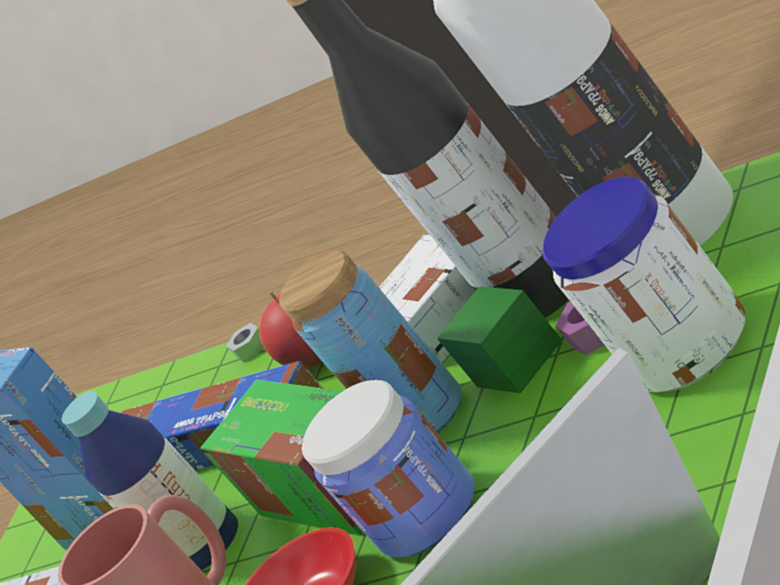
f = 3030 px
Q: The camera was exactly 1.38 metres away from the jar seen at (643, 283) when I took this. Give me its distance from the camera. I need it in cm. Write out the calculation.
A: Distance = 138.0 cm (given)
So the depth is 138.0 cm.
